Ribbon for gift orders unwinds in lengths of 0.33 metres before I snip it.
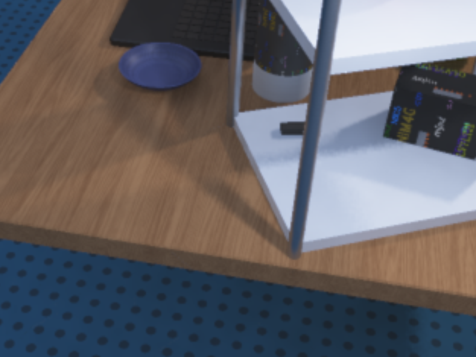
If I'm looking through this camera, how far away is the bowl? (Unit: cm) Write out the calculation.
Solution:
Real size ≈ 10.4 cm
Endpoints: (119, 66), (199, 66)
Apparent size = 199 − 119 = 80 px
Focal length ≈ 740 px
Depth = focal length × real size / apparent size = 740 × 10.4 / 80 = 96.2 cm
